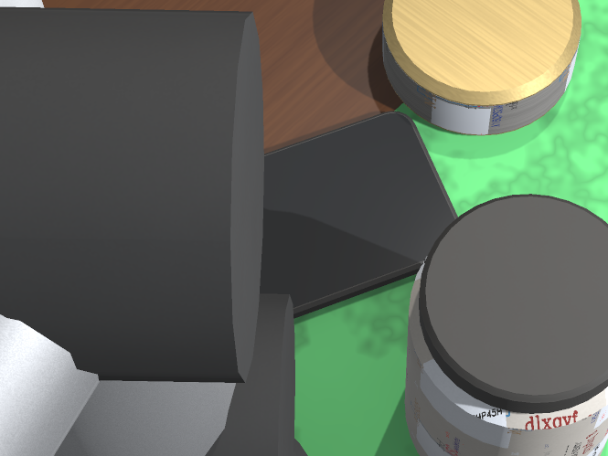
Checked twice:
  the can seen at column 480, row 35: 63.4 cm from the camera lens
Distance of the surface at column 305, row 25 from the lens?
about 67.7 cm
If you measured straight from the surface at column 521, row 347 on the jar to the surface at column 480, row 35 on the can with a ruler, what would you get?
about 17.8 cm
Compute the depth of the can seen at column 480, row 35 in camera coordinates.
63.4 cm
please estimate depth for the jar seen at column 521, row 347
about 49.5 cm
